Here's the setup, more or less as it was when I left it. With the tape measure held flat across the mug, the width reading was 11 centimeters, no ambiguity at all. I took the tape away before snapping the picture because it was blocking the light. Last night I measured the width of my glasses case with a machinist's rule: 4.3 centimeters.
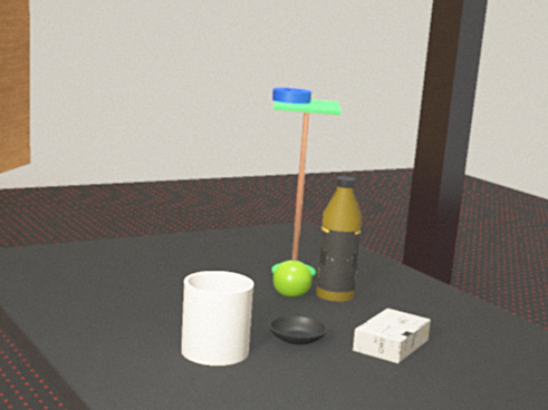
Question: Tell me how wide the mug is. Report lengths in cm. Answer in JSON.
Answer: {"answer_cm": 11}

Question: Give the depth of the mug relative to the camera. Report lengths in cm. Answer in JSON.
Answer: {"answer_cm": 145.3}

